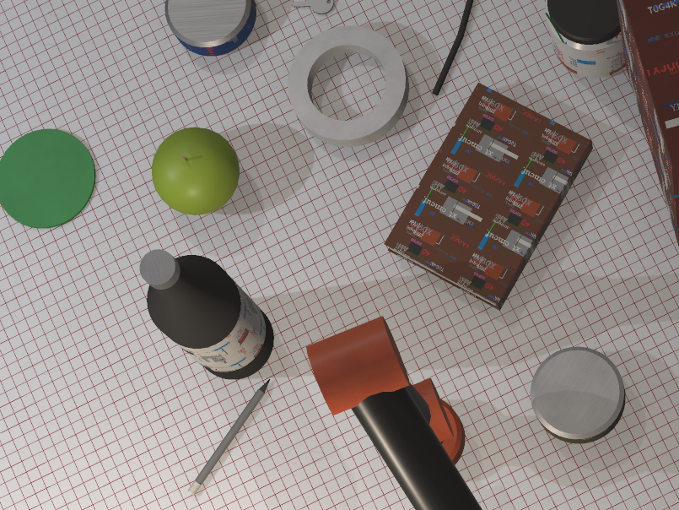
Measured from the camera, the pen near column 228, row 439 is 2.14 m away.
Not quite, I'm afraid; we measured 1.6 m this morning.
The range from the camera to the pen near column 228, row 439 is 1.6 m.
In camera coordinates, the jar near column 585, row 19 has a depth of 1.55 m.
